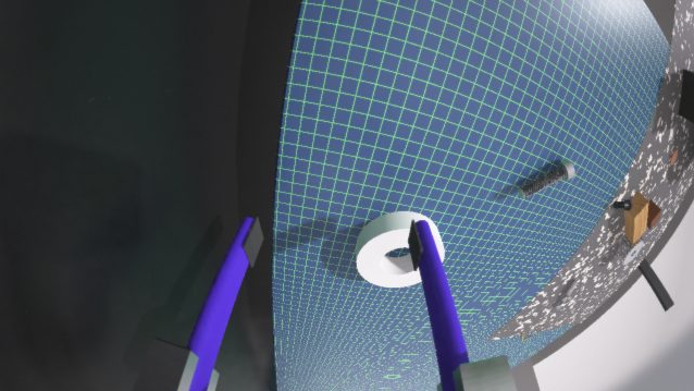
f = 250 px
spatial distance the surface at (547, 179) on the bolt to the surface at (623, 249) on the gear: 268 mm.
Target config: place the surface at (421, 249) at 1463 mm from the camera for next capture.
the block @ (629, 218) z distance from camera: 165 mm.
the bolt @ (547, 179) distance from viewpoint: 146 mm.
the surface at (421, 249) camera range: 118 mm.
